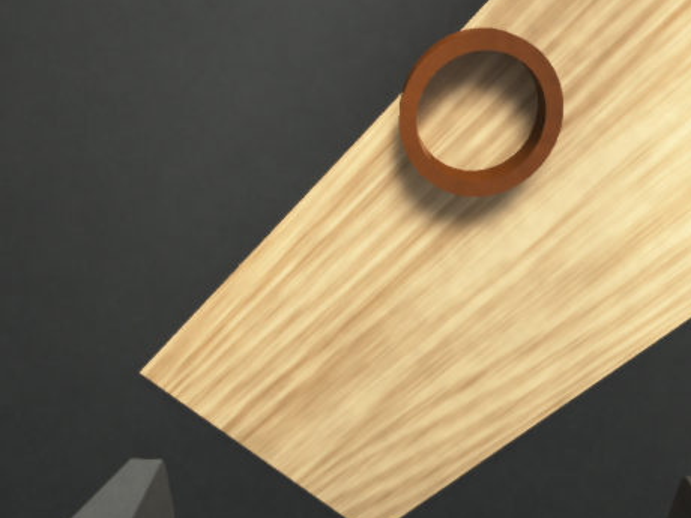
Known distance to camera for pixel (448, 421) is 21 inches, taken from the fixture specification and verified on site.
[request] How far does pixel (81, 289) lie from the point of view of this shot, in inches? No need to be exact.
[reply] 20 inches
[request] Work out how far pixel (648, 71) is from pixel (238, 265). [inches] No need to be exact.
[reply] 13 inches
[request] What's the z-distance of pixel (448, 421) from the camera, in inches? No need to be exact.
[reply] 21 inches
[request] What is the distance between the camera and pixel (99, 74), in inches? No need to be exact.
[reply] 17 inches
